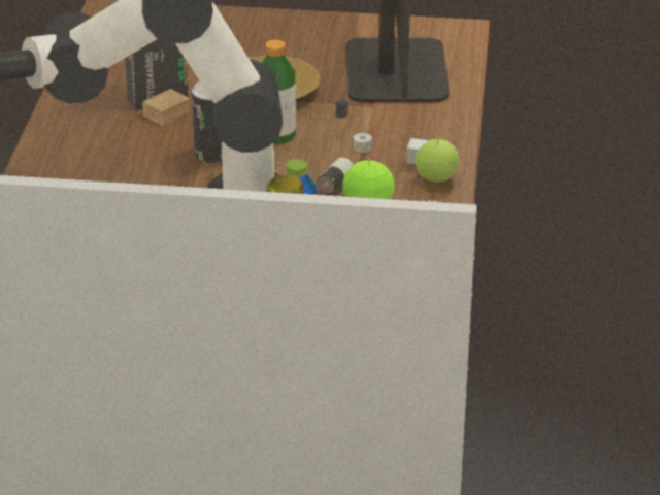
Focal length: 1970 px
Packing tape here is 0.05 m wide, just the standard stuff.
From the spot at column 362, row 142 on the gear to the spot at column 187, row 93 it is 0.34 m.
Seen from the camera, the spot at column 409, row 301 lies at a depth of 2.61 m.
